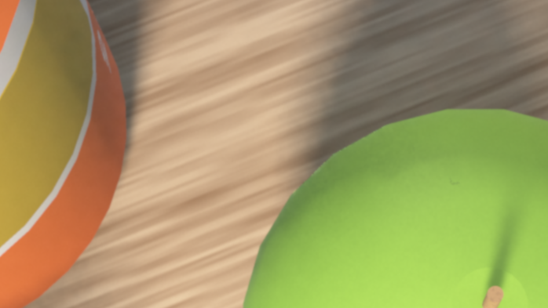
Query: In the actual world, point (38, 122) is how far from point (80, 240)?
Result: 6.5 centimeters.
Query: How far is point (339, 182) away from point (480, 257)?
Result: 3 centimeters.
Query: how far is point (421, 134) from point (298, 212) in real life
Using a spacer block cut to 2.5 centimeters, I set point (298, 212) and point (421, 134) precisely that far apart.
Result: 2.5 centimeters.
